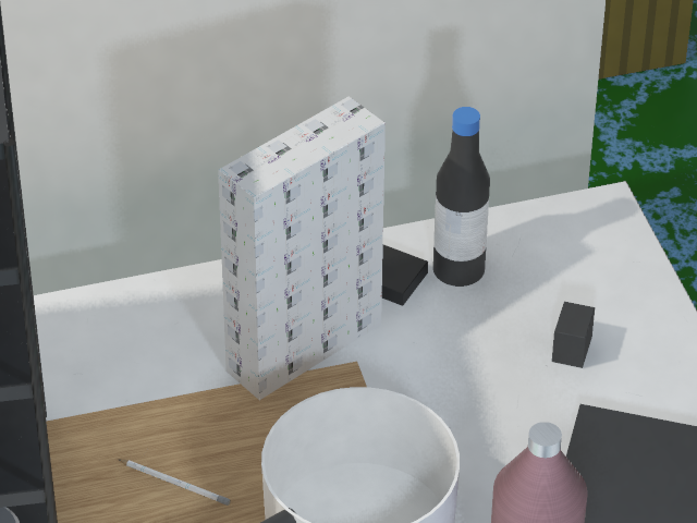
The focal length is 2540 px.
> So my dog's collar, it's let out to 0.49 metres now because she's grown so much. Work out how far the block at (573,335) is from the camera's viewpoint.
The block at (573,335) sits 2.78 metres from the camera.
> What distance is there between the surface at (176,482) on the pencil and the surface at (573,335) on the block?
As the crow flies, the surface at (176,482) on the pencil to the surface at (573,335) on the block is 0.46 metres.
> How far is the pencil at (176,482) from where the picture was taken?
The pencil at (176,482) has a depth from the camera of 2.67 metres.
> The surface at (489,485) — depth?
The surface at (489,485) sits 2.68 metres from the camera.
